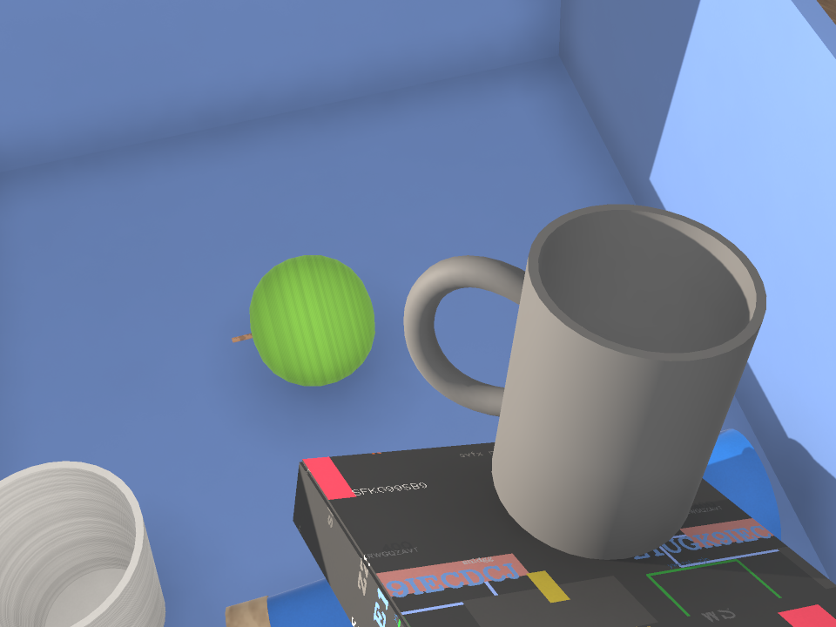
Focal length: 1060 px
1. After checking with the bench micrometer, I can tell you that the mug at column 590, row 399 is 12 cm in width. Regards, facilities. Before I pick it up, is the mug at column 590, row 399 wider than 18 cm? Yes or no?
No
